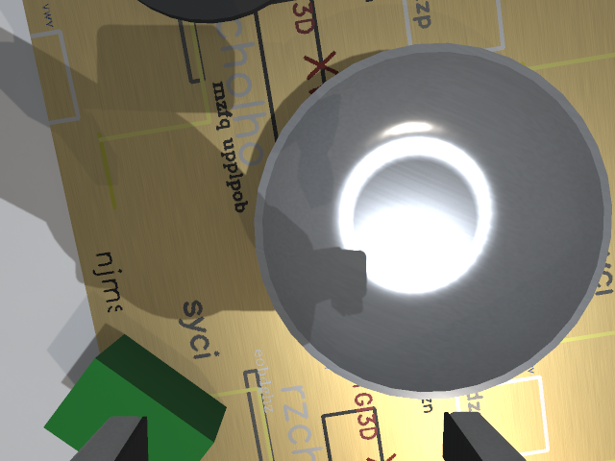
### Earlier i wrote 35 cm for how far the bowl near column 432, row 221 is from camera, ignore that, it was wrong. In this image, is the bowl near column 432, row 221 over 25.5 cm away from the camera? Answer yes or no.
No.

